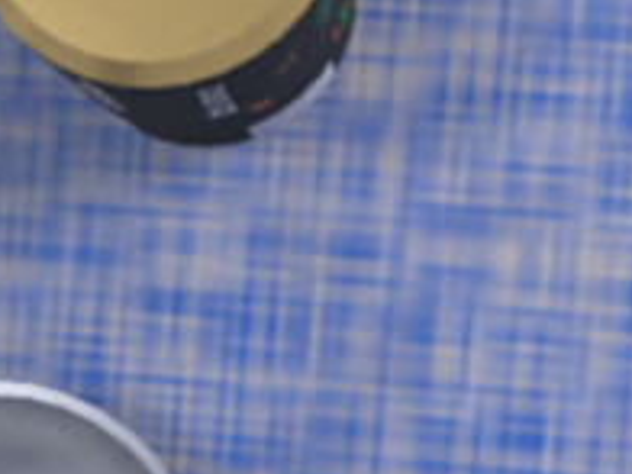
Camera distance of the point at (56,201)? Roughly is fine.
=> 0.42 metres.
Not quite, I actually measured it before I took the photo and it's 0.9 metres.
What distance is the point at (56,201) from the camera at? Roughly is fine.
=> 0.9 metres.
